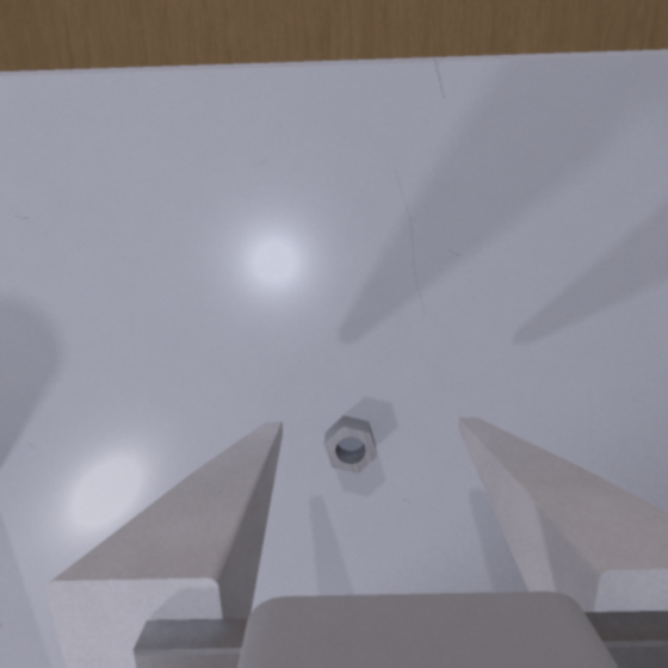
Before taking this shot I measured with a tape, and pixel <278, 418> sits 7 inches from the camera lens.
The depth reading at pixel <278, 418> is 7 inches.
